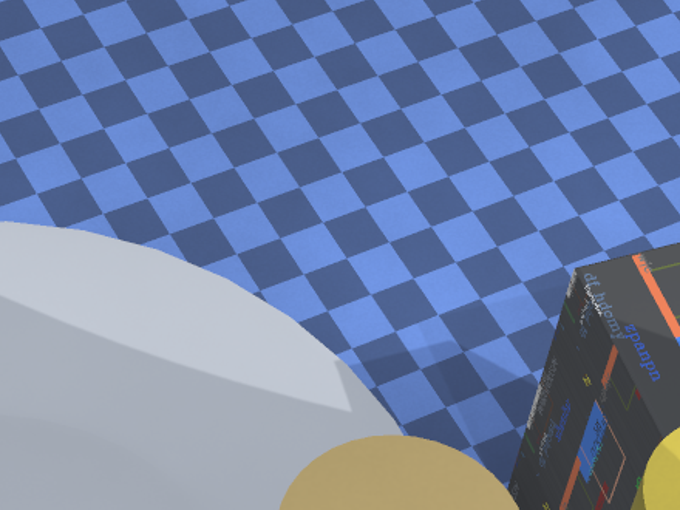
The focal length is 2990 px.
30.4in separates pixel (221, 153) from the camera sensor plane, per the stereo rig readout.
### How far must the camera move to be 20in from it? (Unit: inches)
10.4in.

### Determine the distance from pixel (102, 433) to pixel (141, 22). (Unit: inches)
5.3in.

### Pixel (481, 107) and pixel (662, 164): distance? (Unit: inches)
2in.

